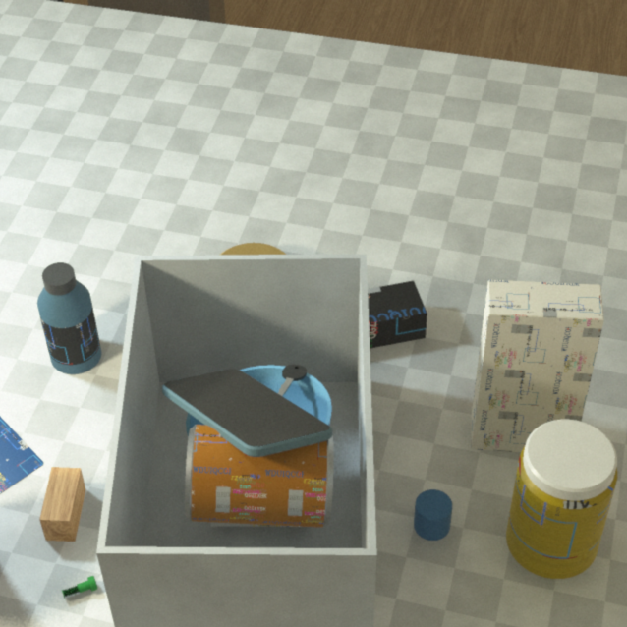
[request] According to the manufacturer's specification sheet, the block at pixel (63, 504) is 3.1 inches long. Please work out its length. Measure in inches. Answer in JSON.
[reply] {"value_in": 3.1}
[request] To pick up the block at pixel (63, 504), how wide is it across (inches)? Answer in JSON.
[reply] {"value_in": 1.7}
